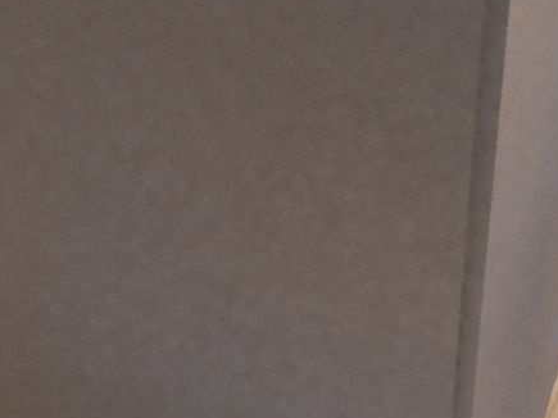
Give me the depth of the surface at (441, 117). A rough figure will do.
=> 0.68 m
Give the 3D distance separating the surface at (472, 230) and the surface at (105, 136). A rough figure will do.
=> 0.07 m
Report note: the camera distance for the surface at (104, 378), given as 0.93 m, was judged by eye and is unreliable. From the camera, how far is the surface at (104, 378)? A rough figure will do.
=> 0.88 m
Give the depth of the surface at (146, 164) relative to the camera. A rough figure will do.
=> 0.75 m
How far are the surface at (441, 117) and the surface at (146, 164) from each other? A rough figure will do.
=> 0.08 m
